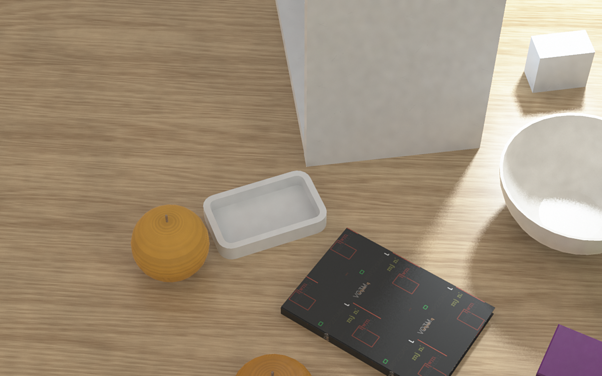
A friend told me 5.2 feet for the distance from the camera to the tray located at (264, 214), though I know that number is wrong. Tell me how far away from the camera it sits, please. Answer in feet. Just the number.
4.3

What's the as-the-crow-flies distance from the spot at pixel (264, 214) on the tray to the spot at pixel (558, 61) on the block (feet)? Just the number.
1.3

